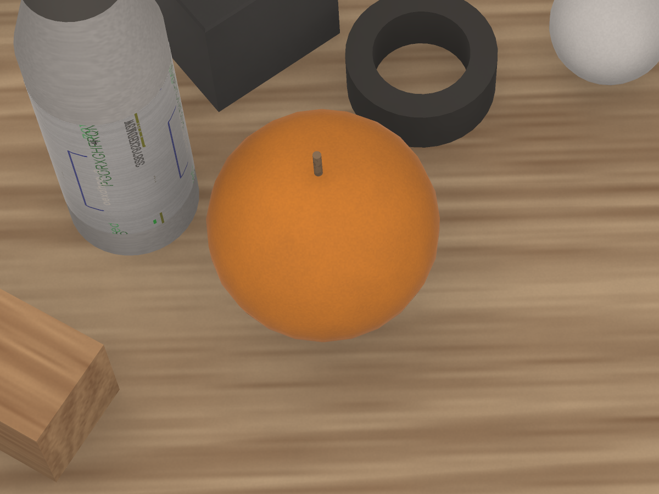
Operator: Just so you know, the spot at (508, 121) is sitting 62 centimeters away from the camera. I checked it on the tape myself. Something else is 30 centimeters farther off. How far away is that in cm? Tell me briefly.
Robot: That comes to 92 centimeters.
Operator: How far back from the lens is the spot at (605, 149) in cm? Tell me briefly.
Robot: Measured from the camera, the spot at (605, 149) is 61.4 centimeters away.
